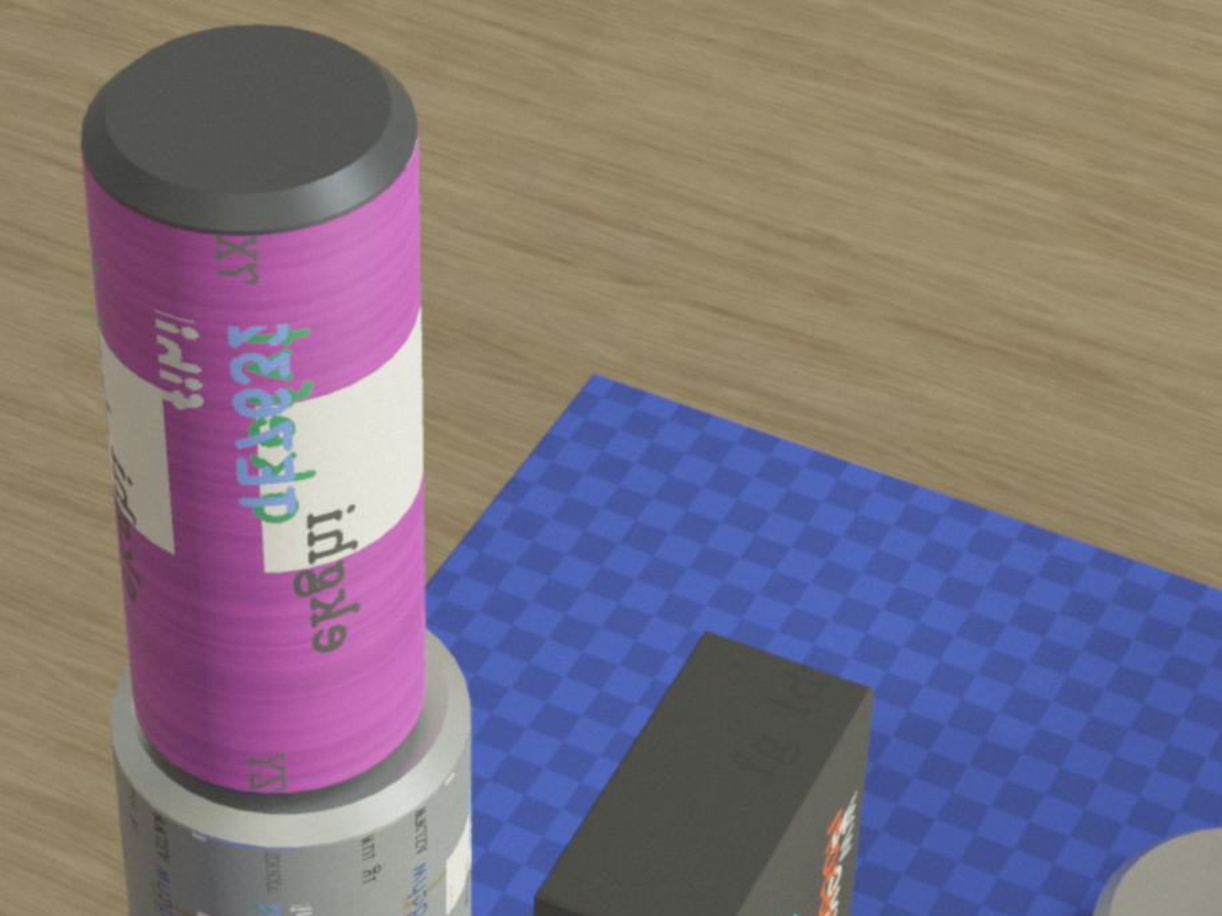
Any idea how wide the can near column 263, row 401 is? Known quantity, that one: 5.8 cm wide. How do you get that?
Physical size = 5.8 cm (from the question)
Answer: 5.8 cm
